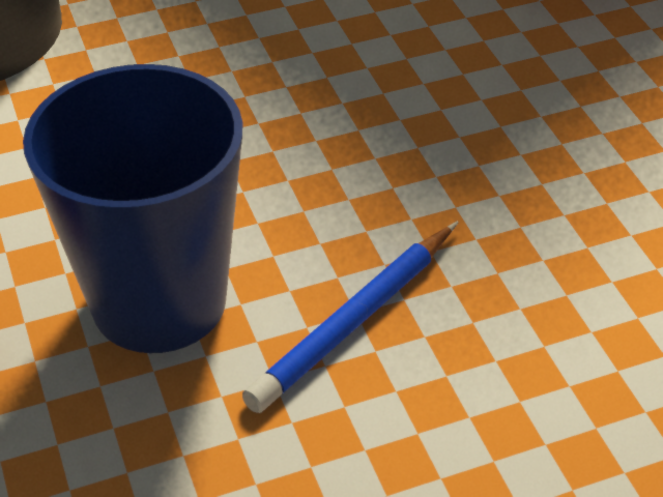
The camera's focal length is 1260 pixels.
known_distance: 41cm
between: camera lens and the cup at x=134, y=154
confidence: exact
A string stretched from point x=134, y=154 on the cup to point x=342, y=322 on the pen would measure 9cm.
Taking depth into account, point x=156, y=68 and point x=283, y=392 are 11cm apart.
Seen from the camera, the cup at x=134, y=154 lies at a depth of 41cm.
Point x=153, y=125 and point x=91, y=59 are 13cm apart.
